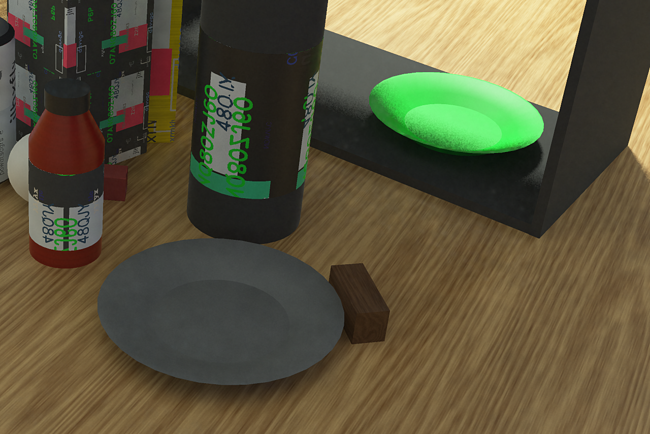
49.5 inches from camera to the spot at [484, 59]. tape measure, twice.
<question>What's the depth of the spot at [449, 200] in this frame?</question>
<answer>39.1 inches</answer>
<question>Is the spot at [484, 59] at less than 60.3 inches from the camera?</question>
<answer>yes</answer>
